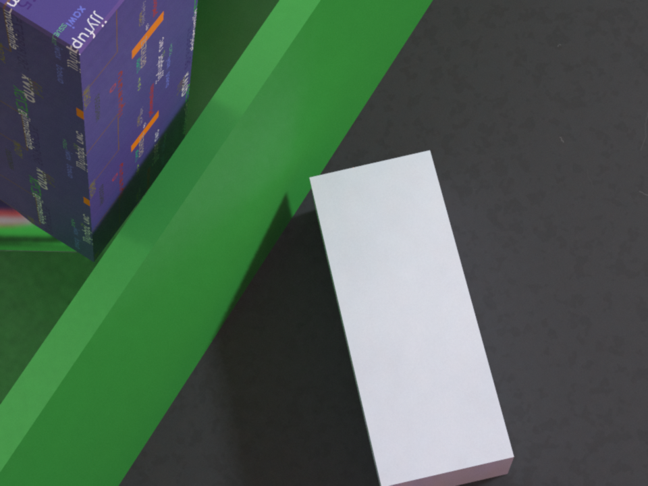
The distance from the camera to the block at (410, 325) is 49.1 centimetres.
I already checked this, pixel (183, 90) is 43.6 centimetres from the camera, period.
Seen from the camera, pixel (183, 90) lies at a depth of 43.6 centimetres.
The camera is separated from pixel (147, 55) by 37.3 centimetres.
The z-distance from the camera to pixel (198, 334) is 50.8 centimetres.
